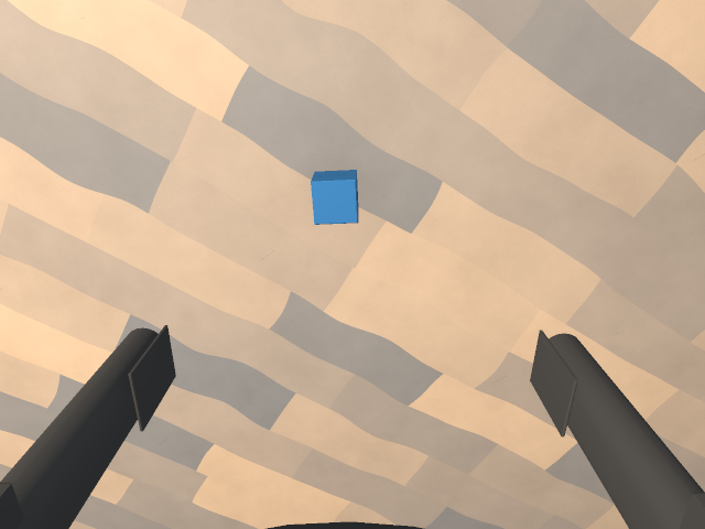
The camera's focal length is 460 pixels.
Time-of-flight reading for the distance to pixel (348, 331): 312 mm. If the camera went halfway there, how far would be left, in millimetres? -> 156 mm
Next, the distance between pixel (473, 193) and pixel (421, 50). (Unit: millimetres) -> around 84 mm
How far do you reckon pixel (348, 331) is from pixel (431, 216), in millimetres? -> around 95 mm
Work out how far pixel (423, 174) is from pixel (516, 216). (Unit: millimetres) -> around 62 mm
